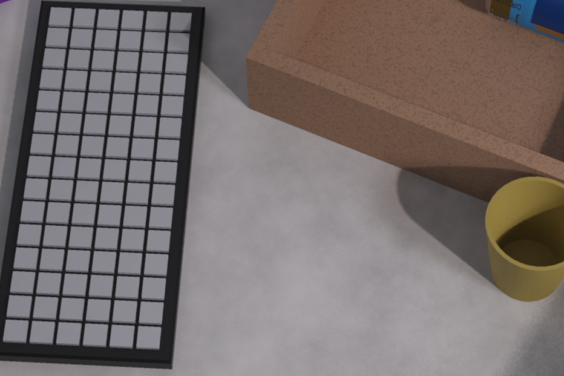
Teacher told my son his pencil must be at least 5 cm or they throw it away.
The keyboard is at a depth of 135 cm.
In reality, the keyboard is 13 cm wide.
